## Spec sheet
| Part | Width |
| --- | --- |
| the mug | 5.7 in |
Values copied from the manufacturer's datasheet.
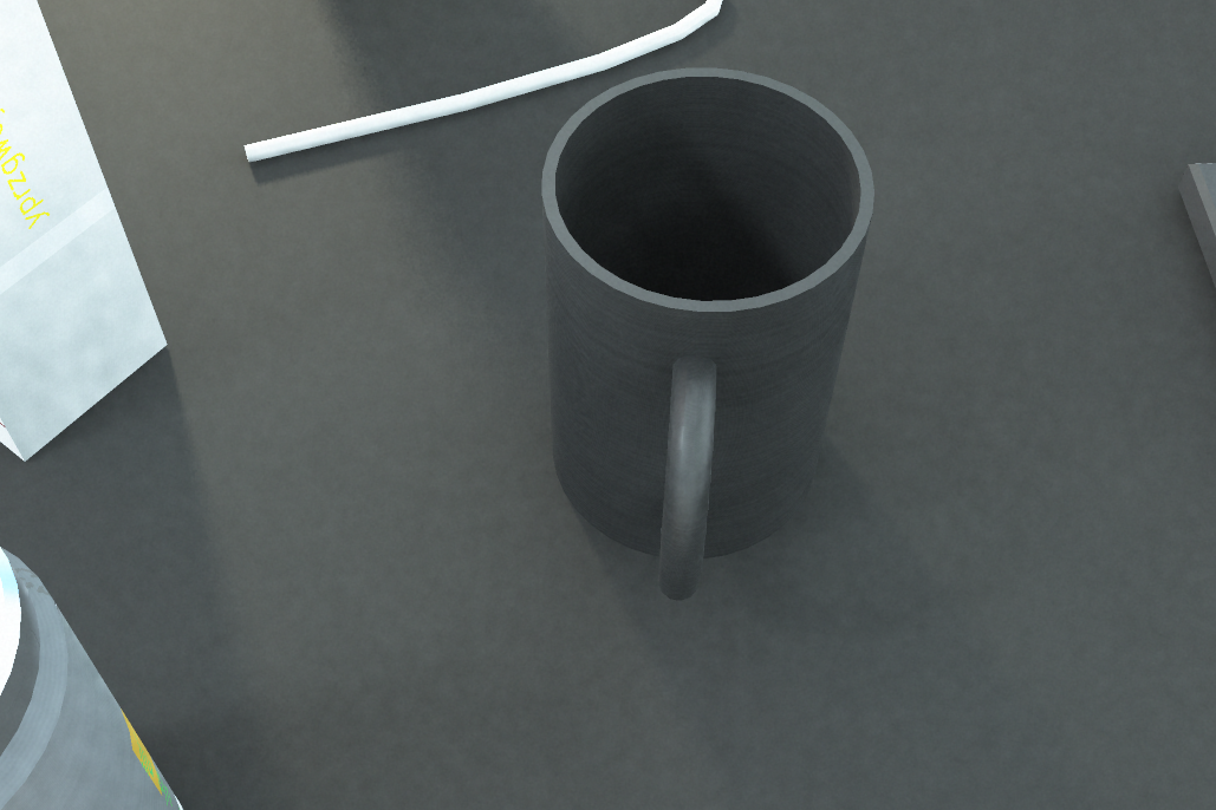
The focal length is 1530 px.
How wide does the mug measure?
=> 5.7 in
